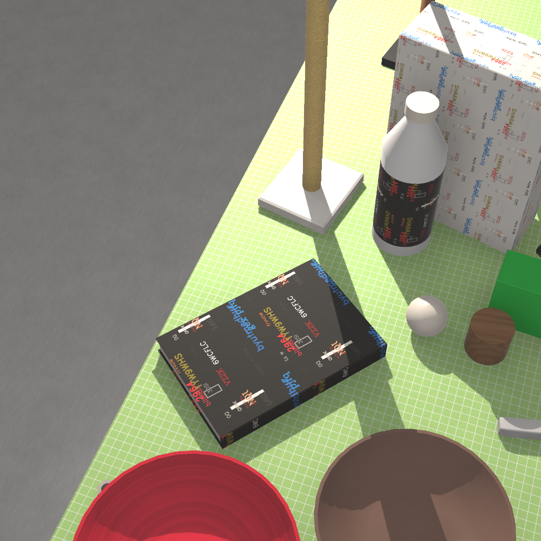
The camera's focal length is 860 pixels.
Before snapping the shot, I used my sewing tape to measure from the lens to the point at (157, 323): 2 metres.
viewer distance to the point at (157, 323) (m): 2
